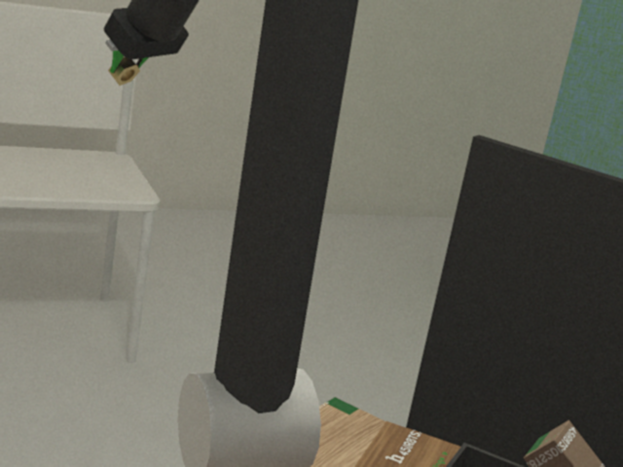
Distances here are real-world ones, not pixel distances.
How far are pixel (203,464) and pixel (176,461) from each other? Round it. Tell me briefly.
roughly 155 cm
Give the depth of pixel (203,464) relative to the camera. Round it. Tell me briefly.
That's 80 cm.
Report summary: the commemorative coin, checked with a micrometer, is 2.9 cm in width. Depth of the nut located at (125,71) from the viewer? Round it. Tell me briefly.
Approximately 123 cm.
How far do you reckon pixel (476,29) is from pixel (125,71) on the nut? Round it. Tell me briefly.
That's roughly 305 cm.
